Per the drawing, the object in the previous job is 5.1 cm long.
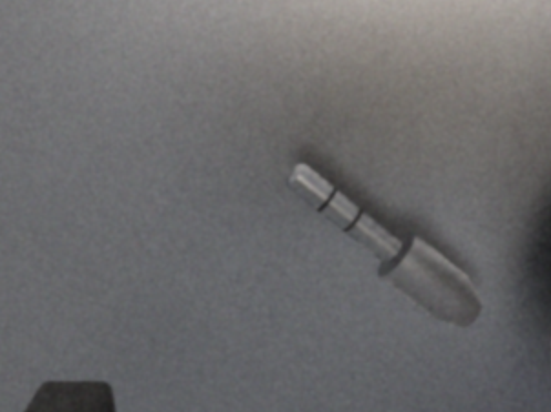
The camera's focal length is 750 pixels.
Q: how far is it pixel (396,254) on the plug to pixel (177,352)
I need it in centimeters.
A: 6 cm
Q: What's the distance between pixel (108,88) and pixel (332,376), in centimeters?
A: 9 cm
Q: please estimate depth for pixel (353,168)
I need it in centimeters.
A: 17 cm
